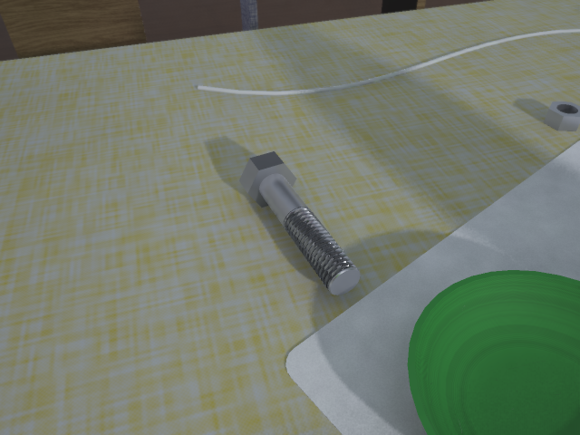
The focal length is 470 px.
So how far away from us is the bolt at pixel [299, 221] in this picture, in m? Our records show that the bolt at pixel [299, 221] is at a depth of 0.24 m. 0.24
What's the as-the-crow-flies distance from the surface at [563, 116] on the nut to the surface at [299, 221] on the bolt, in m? 0.223
